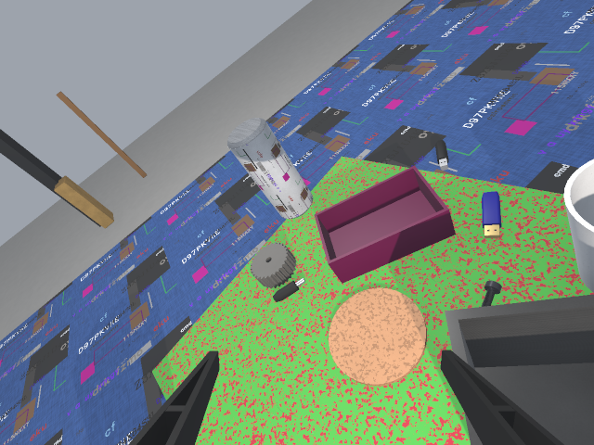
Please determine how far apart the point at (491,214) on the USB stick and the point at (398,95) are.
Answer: 29.8 centimeters
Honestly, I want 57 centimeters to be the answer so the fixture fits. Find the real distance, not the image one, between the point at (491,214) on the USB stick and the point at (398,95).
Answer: 29.8 centimeters
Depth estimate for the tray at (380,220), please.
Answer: 37.1 centimeters
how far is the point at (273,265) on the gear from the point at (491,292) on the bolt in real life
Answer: 21.5 centimeters
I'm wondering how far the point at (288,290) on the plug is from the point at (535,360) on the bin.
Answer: 21.9 centimeters
